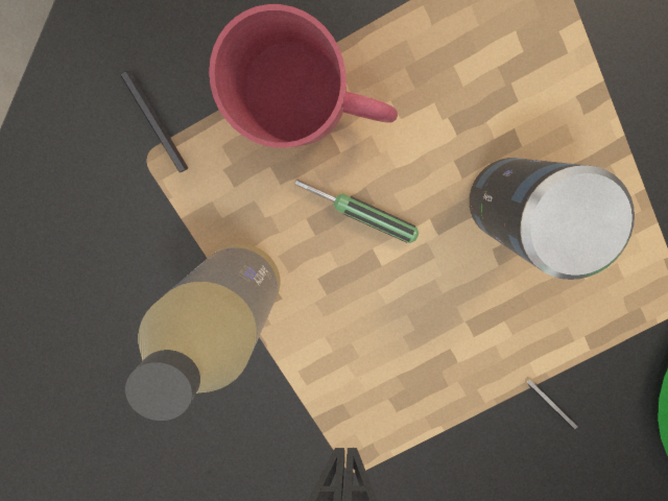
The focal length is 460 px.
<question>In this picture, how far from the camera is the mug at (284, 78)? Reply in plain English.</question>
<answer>34.4 centimeters, roughly.</answer>
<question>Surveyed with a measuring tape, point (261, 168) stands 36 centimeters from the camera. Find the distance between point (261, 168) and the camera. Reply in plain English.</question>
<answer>36 centimeters from the camera.</answer>
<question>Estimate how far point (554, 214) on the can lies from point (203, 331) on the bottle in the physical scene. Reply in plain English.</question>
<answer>Straight line: 19.8 centimeters.</answer>
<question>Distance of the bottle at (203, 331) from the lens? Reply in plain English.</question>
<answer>It's 24.3 centimeters away.</answer>
